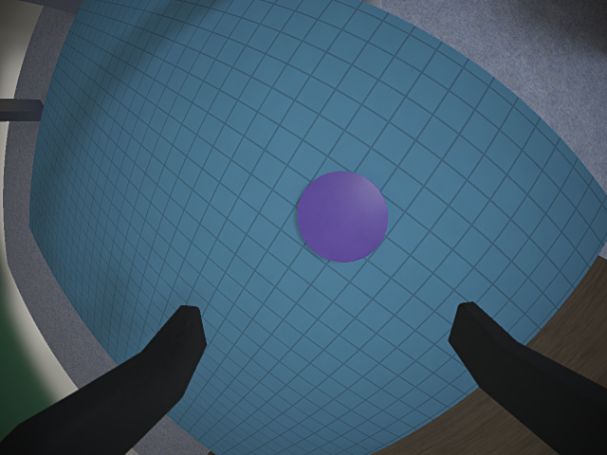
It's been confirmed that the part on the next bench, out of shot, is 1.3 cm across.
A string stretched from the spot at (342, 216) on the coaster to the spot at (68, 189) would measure 63 cm.
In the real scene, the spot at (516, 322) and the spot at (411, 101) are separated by 29 cm, point to point.
